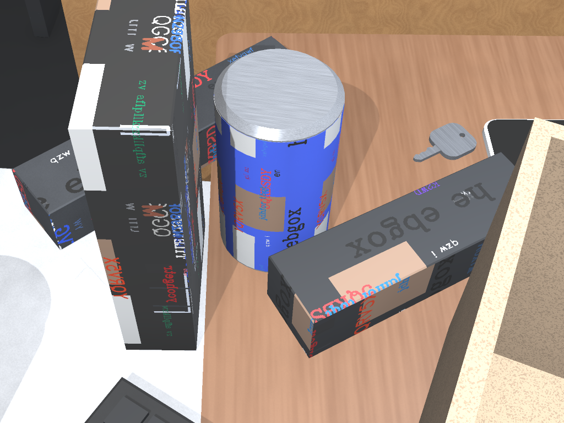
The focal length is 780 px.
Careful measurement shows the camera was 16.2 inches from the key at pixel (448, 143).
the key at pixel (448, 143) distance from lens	16.2 inches
